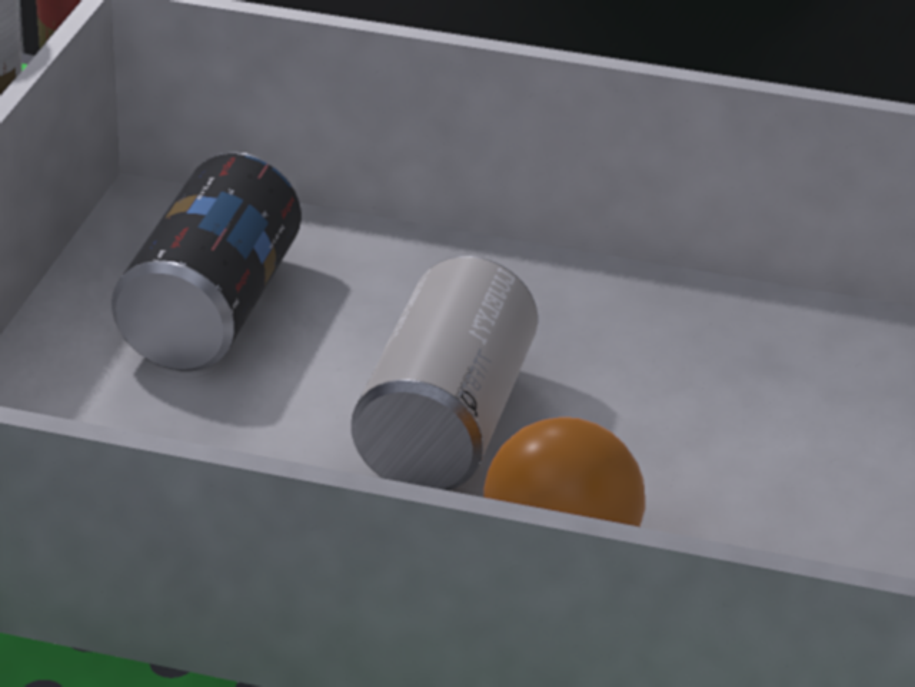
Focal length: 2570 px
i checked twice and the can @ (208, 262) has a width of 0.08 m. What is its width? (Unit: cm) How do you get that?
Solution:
True span ≈ 8.0 cm (from the question)
No estimate is needed, so the answer is 8.0 cm.
